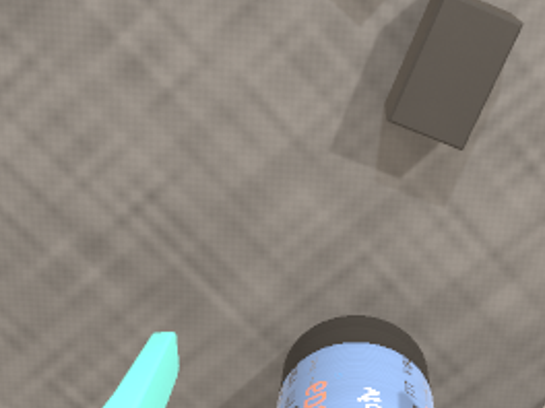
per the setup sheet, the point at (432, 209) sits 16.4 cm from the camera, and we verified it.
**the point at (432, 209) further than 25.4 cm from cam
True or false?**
False.

